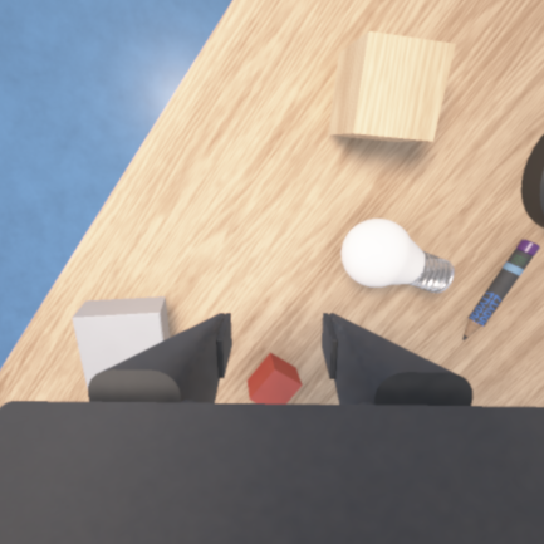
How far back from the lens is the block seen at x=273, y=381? Seen from the camera, the block seen at x=273, y=381 lies at a depth of 10.7 in.
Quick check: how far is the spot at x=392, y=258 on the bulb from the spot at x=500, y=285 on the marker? The segment joining the spot at x=392, y=258 on the bulb and the spot at x=500, y=285 on the marker has a length of 4.8 in.
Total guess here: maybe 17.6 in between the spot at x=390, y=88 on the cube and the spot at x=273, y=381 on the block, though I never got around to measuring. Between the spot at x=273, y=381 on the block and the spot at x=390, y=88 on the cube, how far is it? The Euclidean distance from the spot at x=390, y=88 on the cube to the spot at x=273, y=381 on the block measures 8 in.
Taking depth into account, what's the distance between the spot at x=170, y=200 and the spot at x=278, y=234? A straight line from the spot at x=170, y=200 to the spot at x=278, y=234 would be 3 in long.
